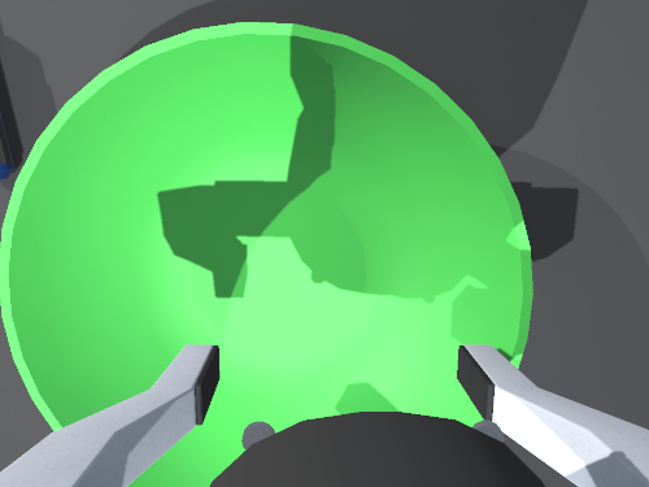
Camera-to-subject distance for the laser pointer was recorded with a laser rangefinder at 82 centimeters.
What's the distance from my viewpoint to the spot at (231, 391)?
I'd say 19.7 centimeters.

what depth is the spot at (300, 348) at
Close to 20 centimeters.

